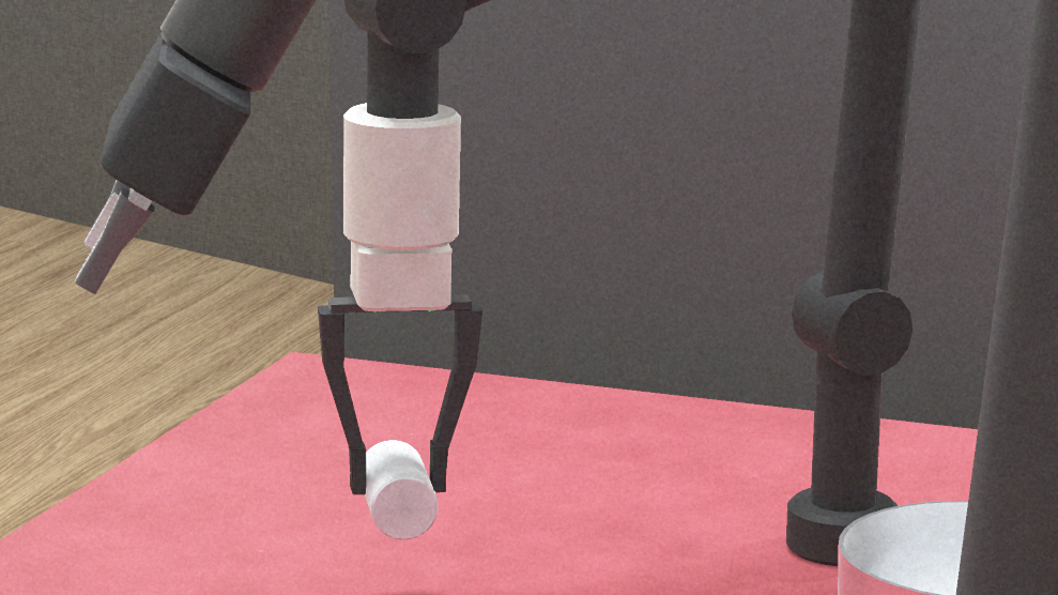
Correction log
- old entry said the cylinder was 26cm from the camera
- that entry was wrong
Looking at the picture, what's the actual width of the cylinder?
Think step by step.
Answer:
Depth ≈ 177.4 cm
Opposite edges: (367, 500), (429, 479)
Size in the image = √((429 - 367)² + (500 - 479)²) = 65 px
Focal length ≈ 2810 px
Physical size = depth × size in the image / focal length = 177.4 × 65 / 2810 = 4.1 cm
